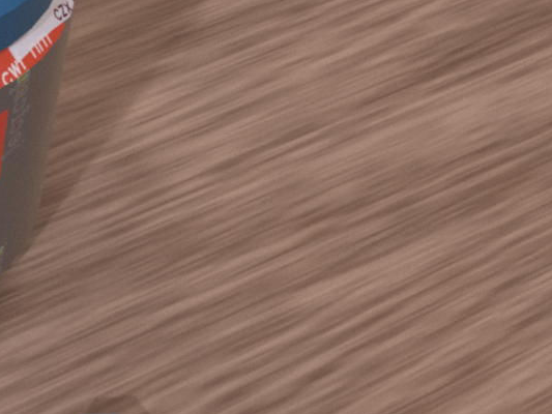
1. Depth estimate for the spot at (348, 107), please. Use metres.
0.439 m
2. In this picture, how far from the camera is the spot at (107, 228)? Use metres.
0.402 m
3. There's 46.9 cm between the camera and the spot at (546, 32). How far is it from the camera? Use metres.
0.469 m
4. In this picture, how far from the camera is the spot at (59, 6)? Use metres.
0.323 m
